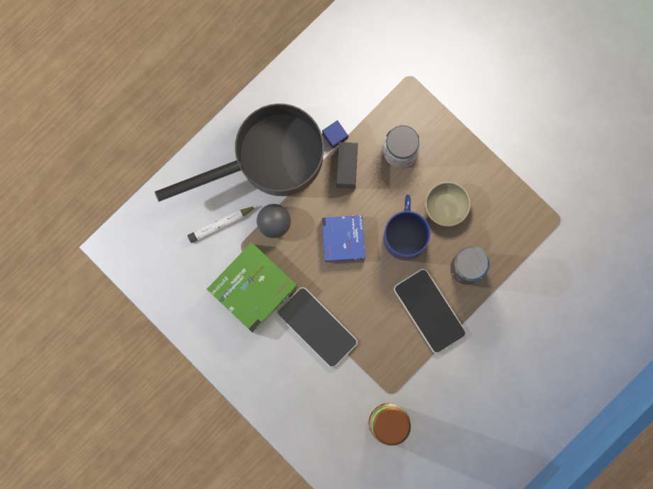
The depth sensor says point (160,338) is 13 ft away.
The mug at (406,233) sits 10.3 ft from the camera.
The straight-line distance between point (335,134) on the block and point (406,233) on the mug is 0.8 ft.
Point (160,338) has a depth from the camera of 13 ft.
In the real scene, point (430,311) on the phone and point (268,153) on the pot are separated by 1.5 ft, point to point.
